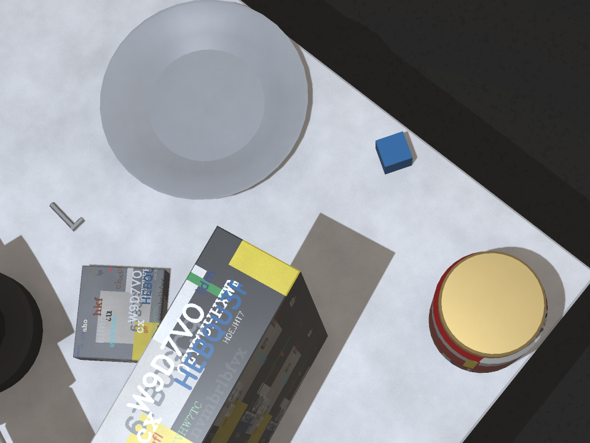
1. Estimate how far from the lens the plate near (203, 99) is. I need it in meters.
around 0.988 m
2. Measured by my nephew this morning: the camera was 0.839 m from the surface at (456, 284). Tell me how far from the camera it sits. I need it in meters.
0.839 m
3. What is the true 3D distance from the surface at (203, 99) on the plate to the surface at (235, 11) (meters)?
around 0.085 m
